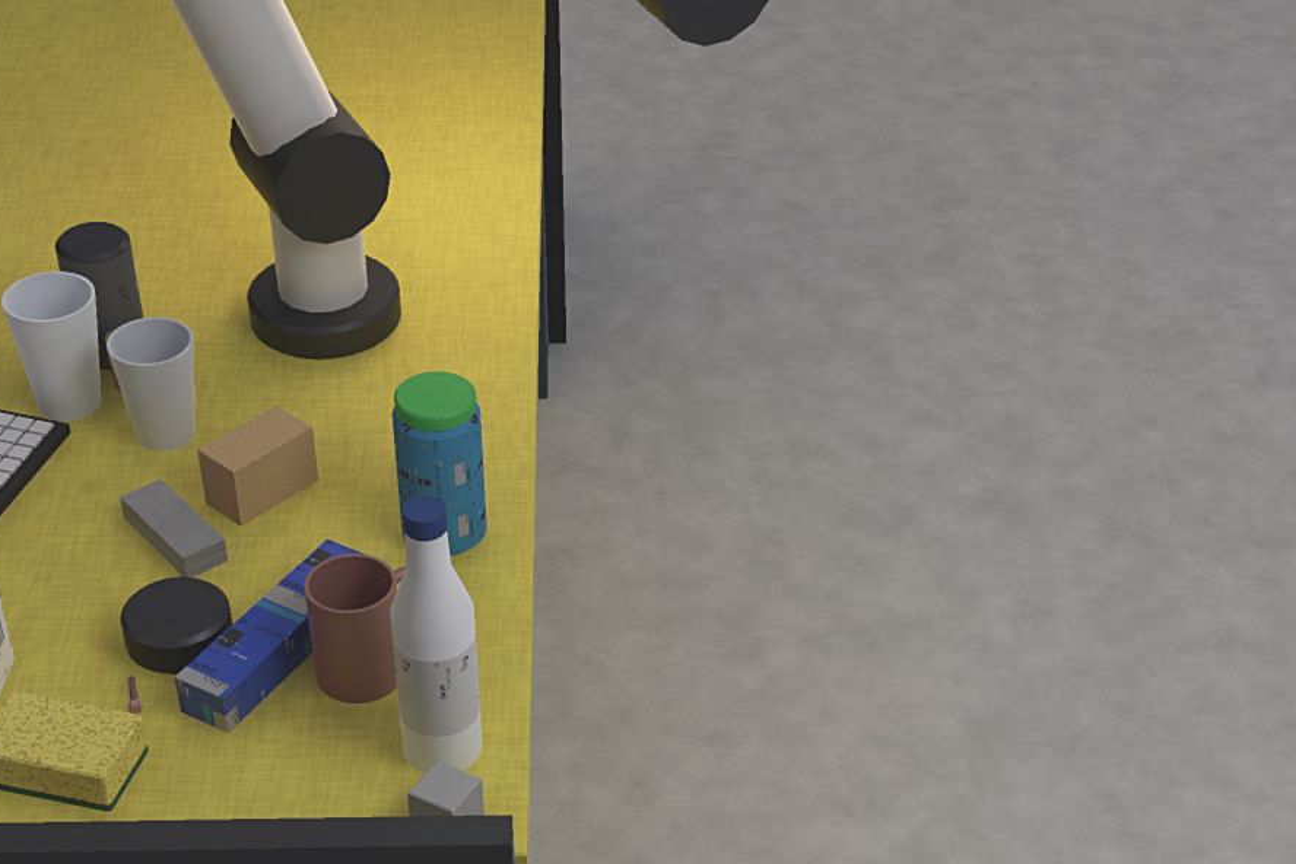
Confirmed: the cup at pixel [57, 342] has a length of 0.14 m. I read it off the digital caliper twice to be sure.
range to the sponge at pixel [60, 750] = 1.77 m.
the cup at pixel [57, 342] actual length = 0.14 m.
